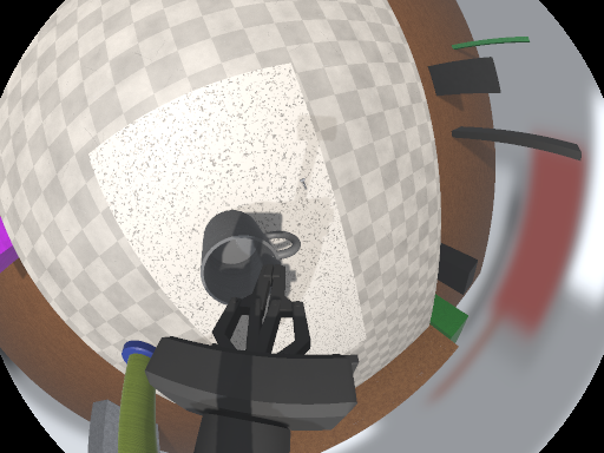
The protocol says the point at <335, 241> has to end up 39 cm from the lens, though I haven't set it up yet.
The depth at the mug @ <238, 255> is 28 cm.
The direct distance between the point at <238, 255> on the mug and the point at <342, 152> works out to 22 cm.
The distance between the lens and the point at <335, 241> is 34 cm.
